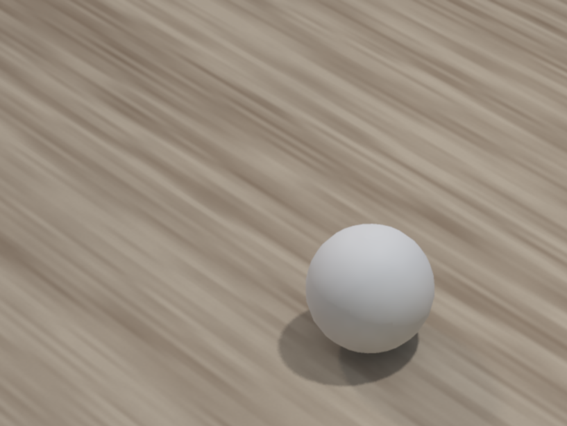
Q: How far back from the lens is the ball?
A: 584 mm
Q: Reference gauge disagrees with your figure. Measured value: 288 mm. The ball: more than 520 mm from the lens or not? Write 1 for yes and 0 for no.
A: 0
